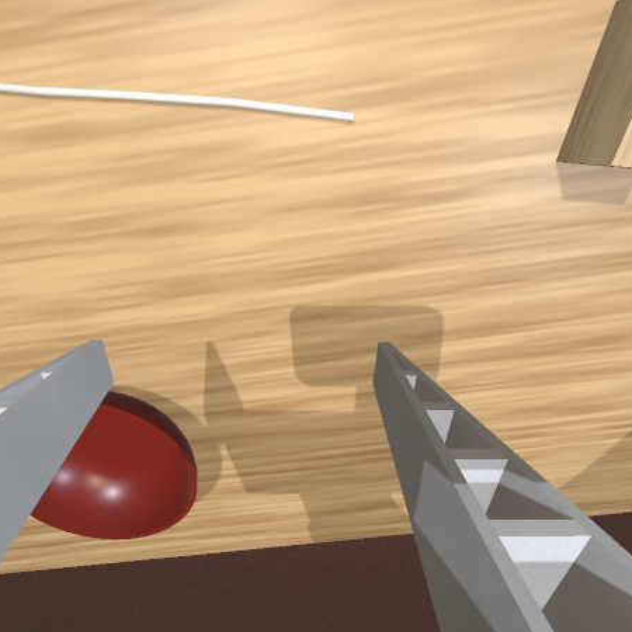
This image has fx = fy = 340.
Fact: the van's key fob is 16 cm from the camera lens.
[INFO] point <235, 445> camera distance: 23 cm.
